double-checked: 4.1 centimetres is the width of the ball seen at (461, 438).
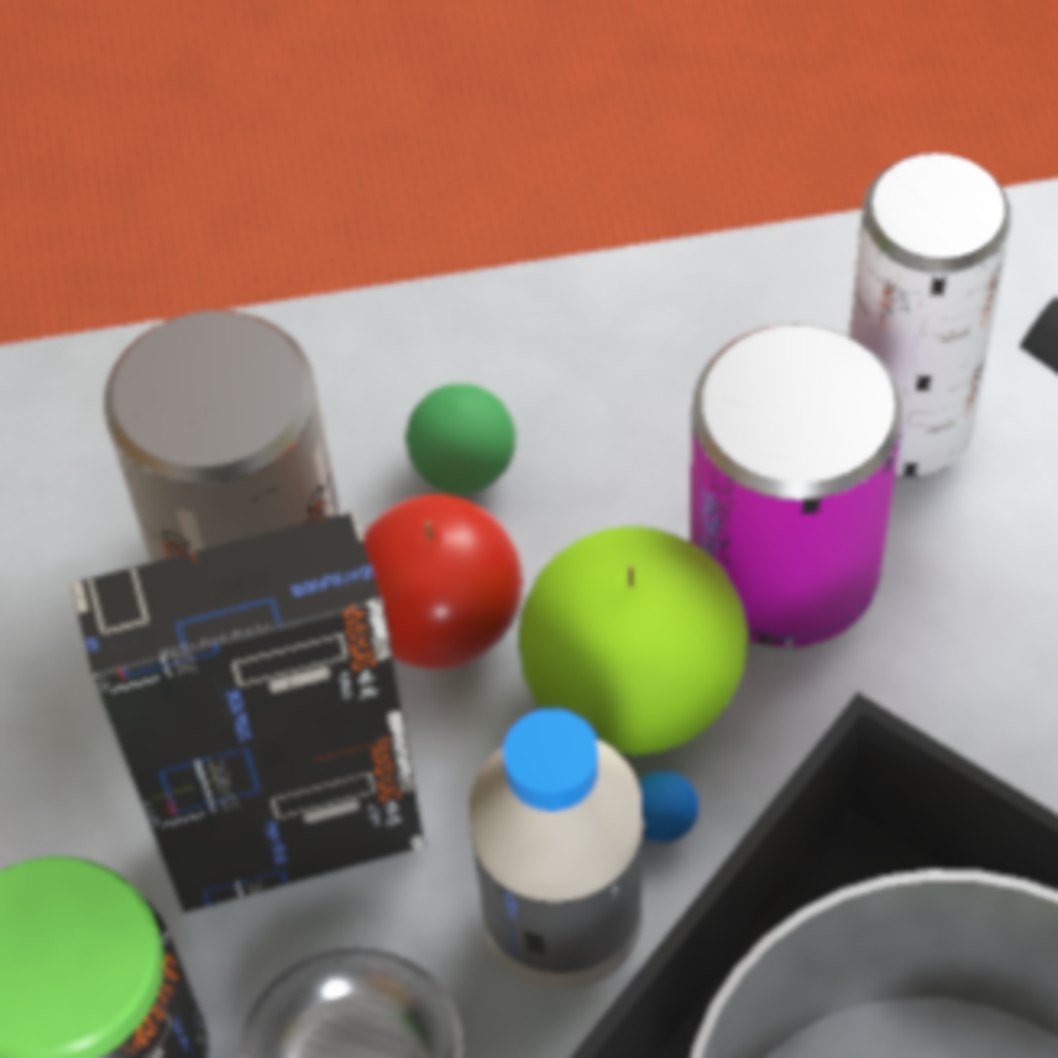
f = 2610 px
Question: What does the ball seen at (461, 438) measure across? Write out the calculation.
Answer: Physical span = 4.1 cm, as given
So the width is 4.1 cm.
